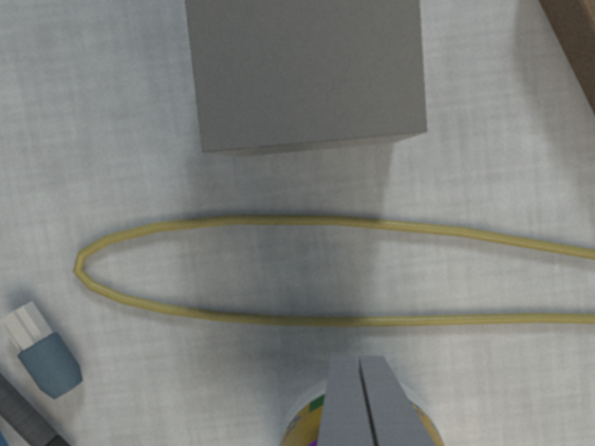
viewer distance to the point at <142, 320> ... 20.6 centimeters
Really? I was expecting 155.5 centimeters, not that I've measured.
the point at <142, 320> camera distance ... 20.6 centimeters
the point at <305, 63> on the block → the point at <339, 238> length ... 8.2 centimeters
